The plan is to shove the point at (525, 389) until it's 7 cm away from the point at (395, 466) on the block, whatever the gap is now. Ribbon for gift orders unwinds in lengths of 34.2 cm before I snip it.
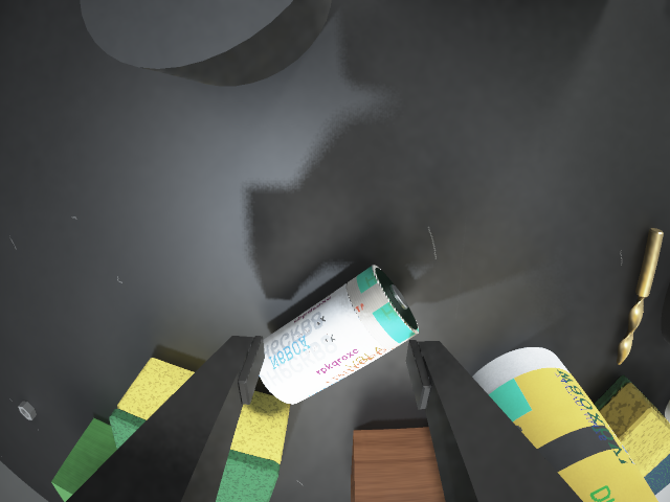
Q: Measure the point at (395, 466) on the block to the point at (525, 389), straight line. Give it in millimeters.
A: About 62 mm
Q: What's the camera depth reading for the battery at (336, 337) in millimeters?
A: About 98 mm
